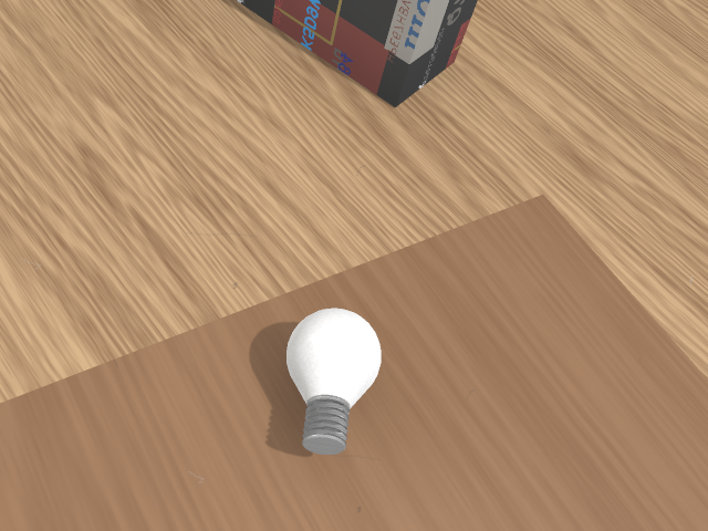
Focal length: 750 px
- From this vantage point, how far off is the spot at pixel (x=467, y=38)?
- roughly 40.1 cm
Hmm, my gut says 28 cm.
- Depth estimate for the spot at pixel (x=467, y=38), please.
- roughly 40.1 cm
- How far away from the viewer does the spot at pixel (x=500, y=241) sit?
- roughly 31.7 cm
